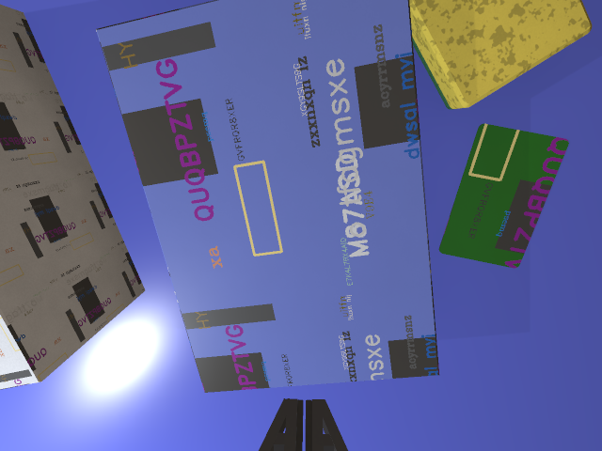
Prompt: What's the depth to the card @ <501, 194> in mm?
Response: 220

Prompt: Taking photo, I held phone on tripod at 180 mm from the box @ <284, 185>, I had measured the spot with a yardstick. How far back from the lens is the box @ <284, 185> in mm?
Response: 180

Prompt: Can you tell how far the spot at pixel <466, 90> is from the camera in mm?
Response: 184

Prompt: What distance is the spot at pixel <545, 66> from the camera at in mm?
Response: 204

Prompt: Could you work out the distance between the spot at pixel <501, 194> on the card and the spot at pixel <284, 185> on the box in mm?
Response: 147

